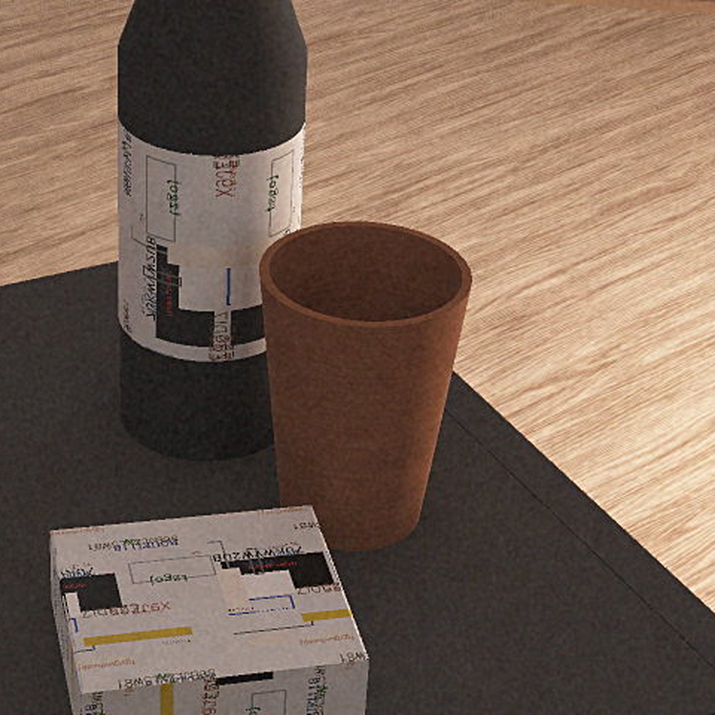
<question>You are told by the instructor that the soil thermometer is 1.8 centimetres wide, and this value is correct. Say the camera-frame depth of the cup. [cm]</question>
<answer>63</answer>
